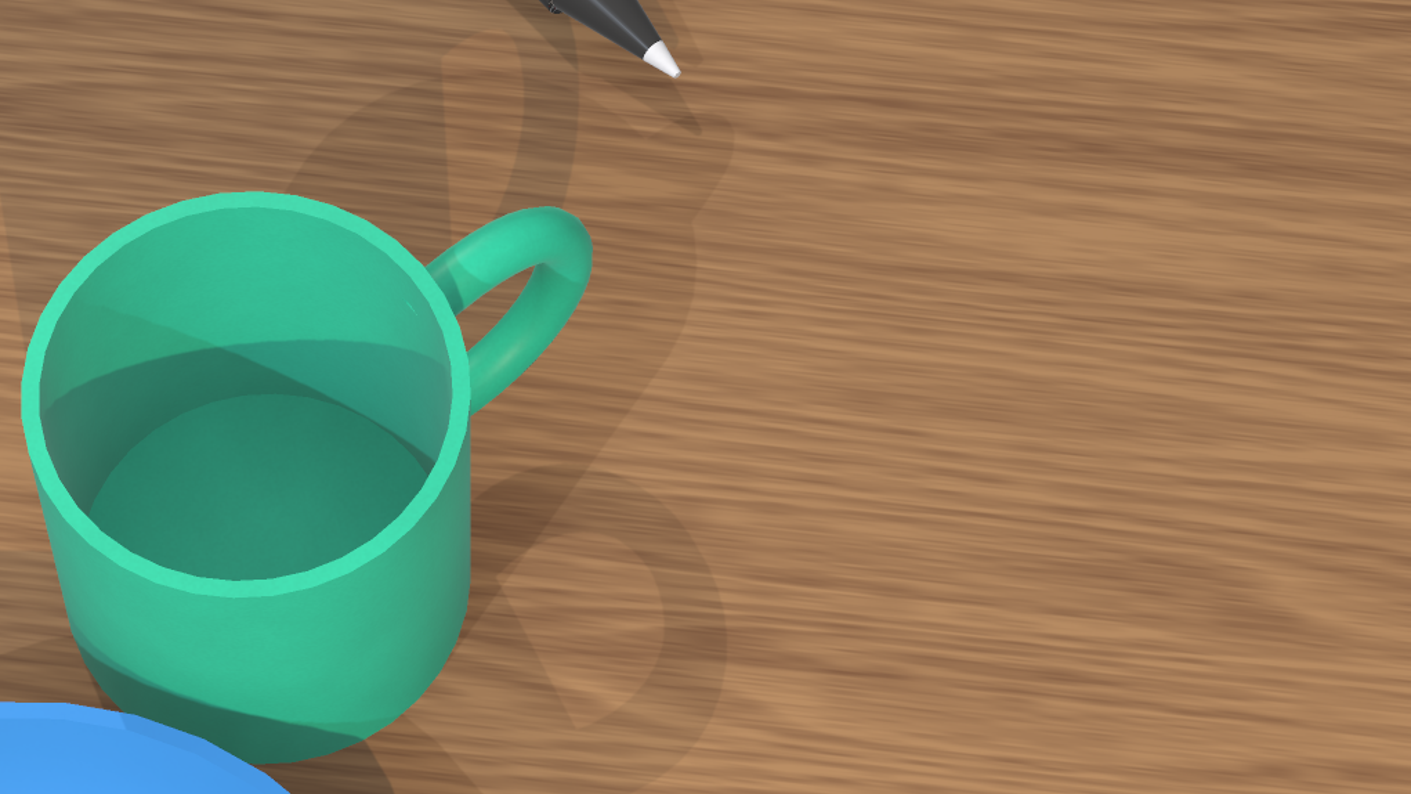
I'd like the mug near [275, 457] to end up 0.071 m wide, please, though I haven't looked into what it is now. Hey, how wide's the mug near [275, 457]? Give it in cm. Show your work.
Depth ≈ 67.9 cm
Endpoints: (28, 347), (470, 510)
Span in the image = √((470 - 28)² + (510 - 347)²) = 471 px
Focal length ≈ 4030 px
Physical span = depth × span in the image / focal length = 67.9 × 471 / 4030 = 7.9 cm
